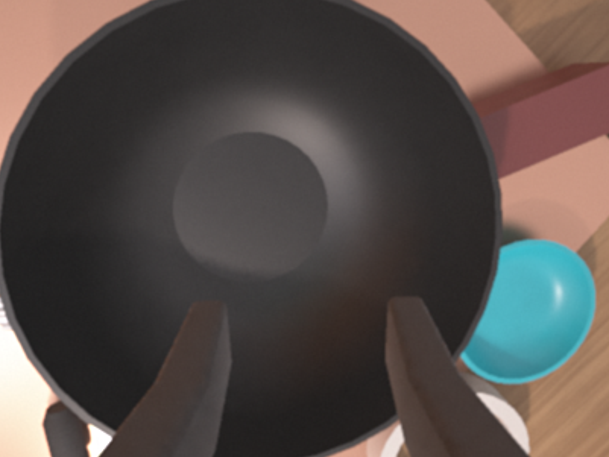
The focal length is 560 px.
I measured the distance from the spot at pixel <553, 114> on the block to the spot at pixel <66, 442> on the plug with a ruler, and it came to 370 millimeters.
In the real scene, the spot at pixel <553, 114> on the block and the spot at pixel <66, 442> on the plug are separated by 370 millimeters, point to point.
